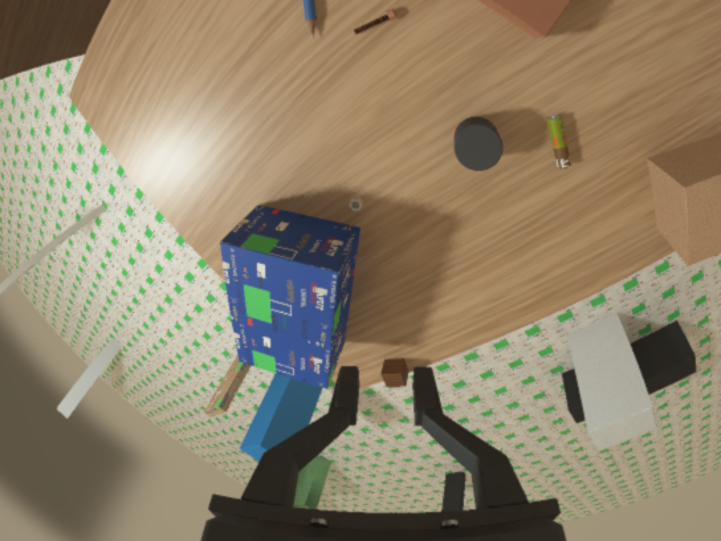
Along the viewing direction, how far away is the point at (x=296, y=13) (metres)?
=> It's roughly 0.279 metres from the lens.
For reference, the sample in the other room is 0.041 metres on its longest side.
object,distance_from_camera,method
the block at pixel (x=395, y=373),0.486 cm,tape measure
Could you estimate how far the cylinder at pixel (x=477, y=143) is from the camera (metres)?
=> It's roughly 0.28 metres from the lens.
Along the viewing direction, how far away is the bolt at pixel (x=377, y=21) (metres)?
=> I'd say 0.265 metres.
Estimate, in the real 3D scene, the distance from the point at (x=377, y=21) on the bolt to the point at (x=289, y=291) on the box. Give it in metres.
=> Looks like 0.268 metres.
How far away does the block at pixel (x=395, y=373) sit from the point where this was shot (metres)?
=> I think there's been a mix-up: it looks like 0.486 metres, not 0.486 cm.
